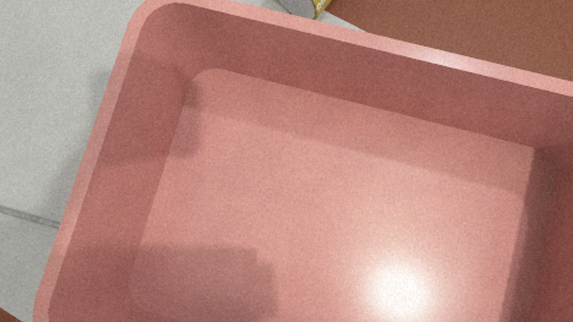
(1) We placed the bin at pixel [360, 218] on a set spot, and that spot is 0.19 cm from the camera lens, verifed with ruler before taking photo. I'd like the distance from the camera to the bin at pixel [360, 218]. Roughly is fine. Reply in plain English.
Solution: 0.19 cm can't be right. It looks like about 0.19 m.
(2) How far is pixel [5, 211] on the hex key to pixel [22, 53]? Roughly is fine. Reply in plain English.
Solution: Around 0.09 m.
